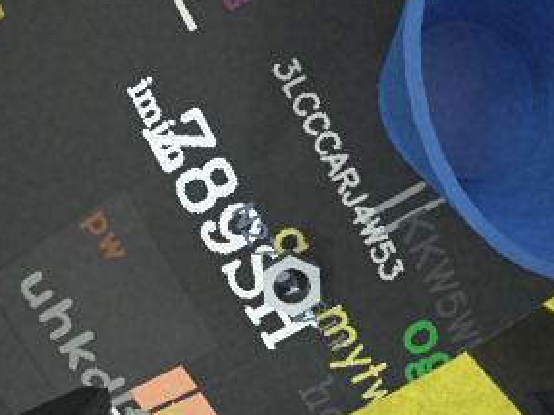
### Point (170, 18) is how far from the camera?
approximately 6 inches

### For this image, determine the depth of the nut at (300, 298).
approximately 6.3 inches

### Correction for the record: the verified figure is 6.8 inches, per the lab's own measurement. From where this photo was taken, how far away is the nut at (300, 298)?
6.8 inches

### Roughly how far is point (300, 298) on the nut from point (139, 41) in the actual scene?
approximately 4.5 inches

